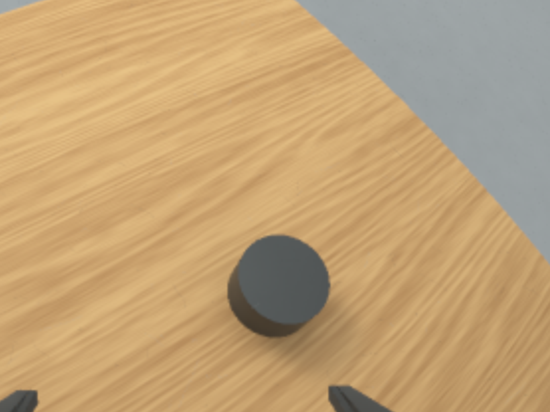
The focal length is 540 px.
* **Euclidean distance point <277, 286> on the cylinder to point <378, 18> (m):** 2.03
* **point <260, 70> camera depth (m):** 0.36
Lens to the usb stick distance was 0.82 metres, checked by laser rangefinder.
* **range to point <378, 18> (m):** 2.07
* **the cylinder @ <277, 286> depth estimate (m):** 0.25
